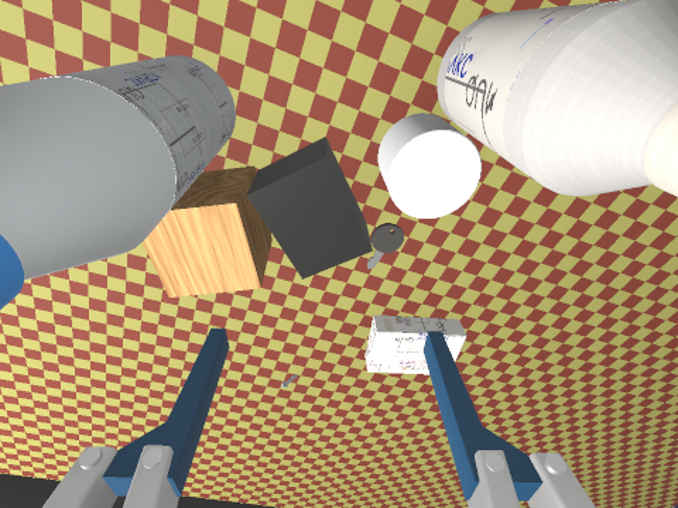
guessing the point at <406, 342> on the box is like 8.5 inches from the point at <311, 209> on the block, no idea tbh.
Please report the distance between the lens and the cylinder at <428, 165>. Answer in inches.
7.4
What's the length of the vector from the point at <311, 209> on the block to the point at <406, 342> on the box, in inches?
6.3
